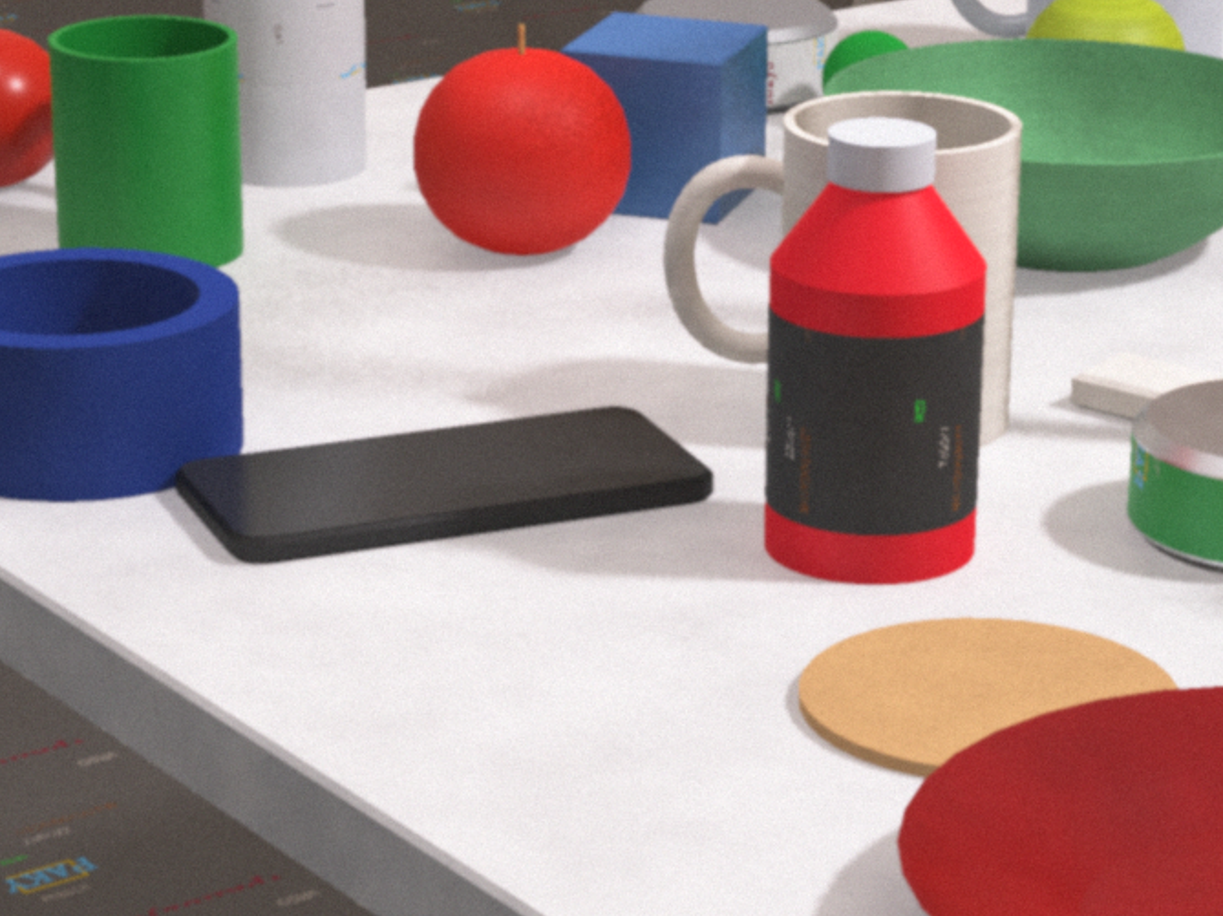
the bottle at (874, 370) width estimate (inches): 2.4
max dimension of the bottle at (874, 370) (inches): 5.1
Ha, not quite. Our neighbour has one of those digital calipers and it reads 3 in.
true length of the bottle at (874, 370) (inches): 3
